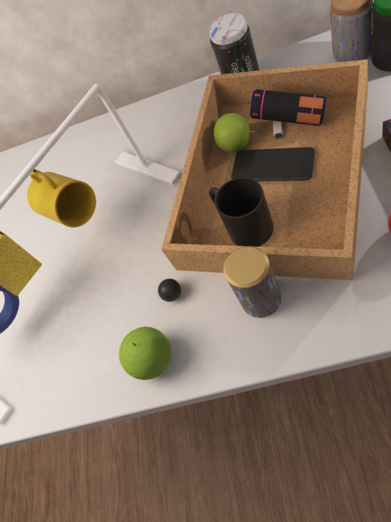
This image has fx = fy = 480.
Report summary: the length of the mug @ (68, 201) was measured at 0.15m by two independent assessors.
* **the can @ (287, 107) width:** 0.07m
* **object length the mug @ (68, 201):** 0.15m
